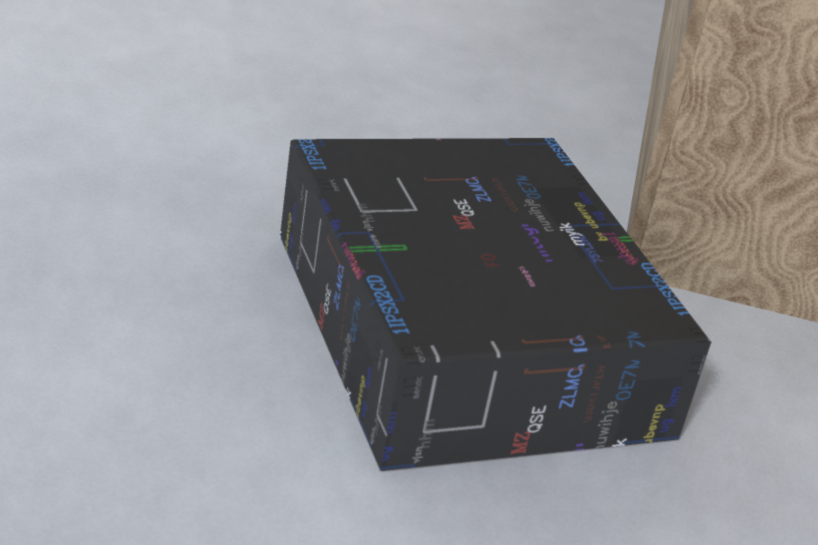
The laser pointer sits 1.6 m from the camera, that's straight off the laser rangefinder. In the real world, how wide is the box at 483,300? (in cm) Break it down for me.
Depth ~ 32.0 cm
Edges: (310, 308), (657, 271)
Size in the image = sqrt((657 - 310)**2 + (308 - 271)**2) = 349 px
Focal length ~ 1380 px
True size = depth * size in the image / focal length = 32.0 * 349 / 1380 = 8.1 cm
